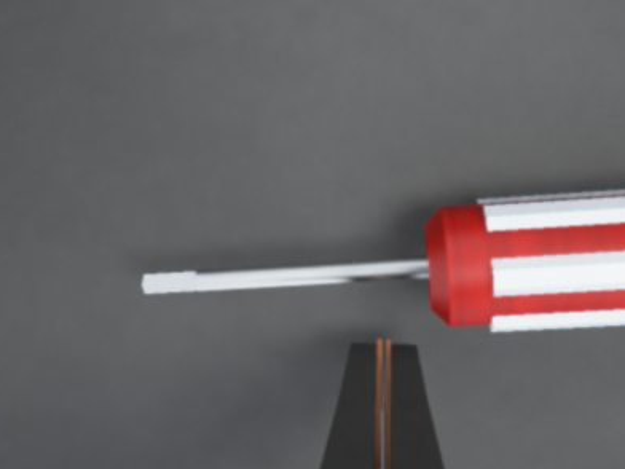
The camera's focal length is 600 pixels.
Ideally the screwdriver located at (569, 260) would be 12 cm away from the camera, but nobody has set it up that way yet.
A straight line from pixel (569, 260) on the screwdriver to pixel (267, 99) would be 6 cm long.
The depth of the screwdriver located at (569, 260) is 9 cm.
